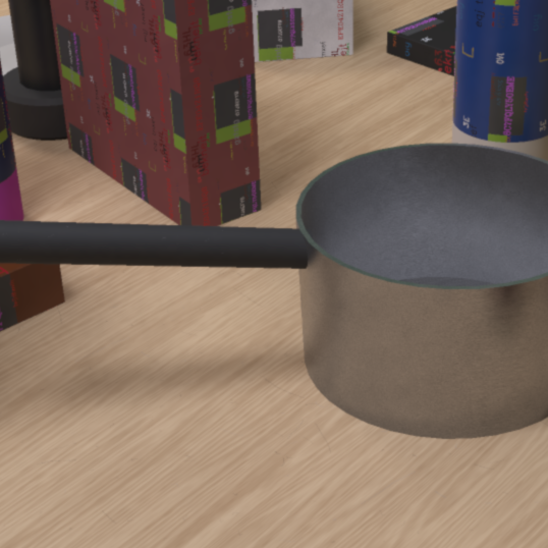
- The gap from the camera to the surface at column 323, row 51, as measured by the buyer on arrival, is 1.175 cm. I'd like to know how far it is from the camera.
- 1.175 cm can't be right. It looks like about 1.175 m.
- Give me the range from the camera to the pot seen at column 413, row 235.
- 0.824 m
